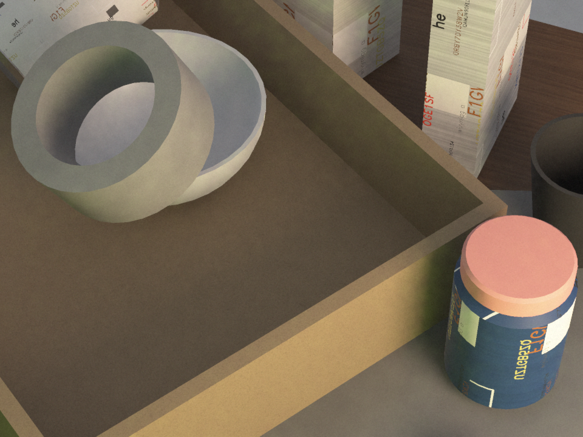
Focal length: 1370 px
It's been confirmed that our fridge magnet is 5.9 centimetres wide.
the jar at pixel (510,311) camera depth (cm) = 71.3
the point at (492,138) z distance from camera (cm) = 91.4
